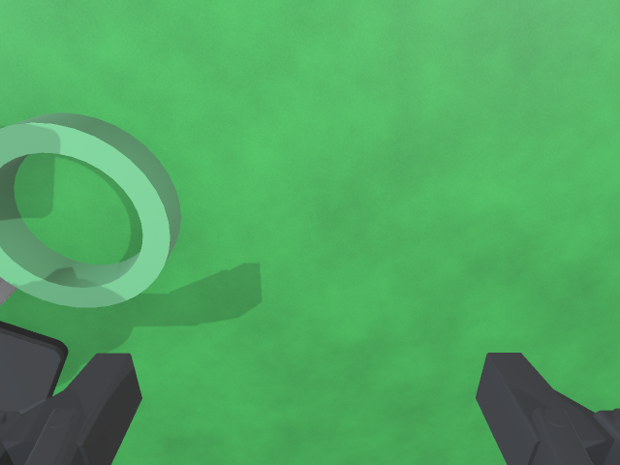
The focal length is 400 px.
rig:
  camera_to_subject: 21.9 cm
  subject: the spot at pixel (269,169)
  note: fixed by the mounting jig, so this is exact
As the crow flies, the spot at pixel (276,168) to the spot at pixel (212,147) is 3.6 cm.
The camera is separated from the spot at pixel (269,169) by 21.9 cm.
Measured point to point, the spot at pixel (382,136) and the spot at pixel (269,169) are 6.4 cm apart.
